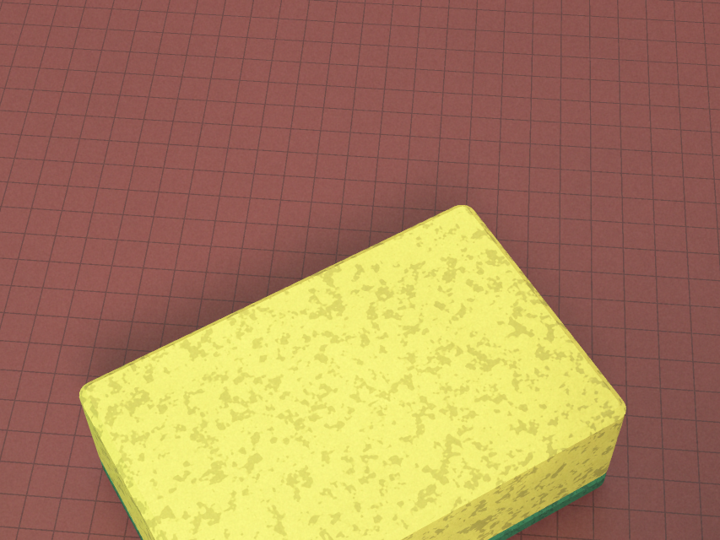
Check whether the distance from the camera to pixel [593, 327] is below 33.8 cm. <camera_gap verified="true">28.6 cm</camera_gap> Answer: yes
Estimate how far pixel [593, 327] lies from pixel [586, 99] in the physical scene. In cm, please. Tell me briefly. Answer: 5.9 cm
